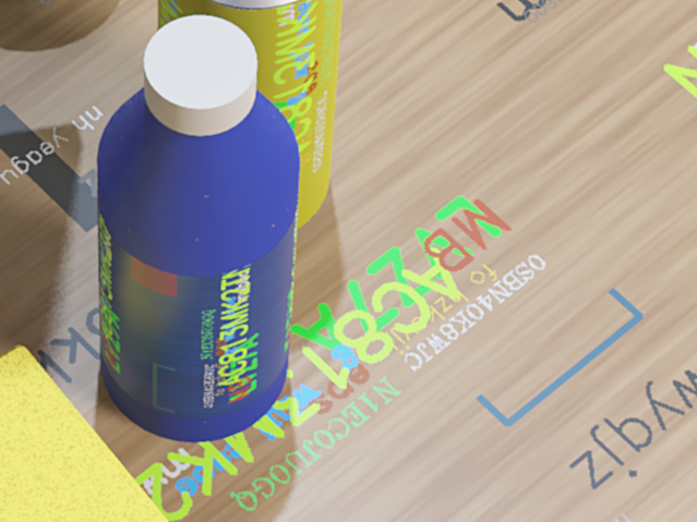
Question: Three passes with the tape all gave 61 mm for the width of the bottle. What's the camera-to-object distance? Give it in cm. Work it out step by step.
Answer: Physical span = 6.1 cm (your figure)
Edge pixels: (97, 228), (296, 228)
Span in pixels = 296 - 97 = 199 px
Focal length ~ 4110 px
Depth = focal length * physical span / span in pixels = 4110 * 6.1 / 199 = 126.0 cm
